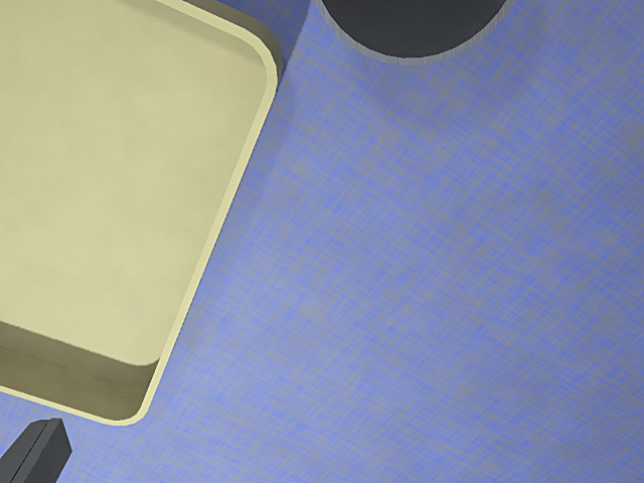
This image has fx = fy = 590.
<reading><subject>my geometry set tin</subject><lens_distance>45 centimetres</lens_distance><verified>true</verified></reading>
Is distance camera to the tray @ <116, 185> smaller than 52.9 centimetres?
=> Yes.
